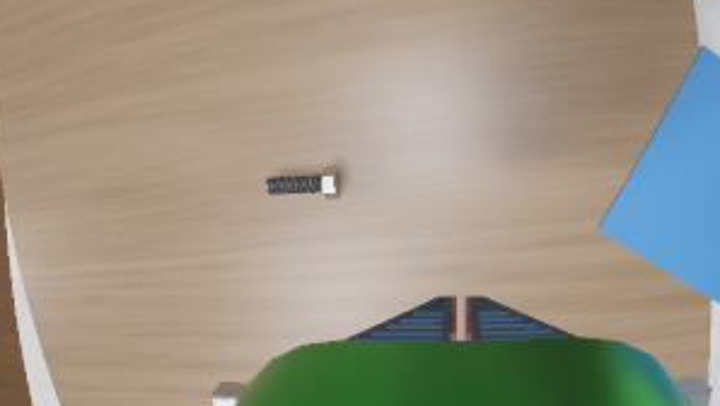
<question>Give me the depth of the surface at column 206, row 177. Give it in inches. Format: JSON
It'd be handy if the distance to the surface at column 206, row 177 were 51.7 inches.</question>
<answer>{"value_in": 10.1}</answer>
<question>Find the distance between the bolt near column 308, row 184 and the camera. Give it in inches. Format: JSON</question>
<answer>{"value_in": 9.4}</answer>
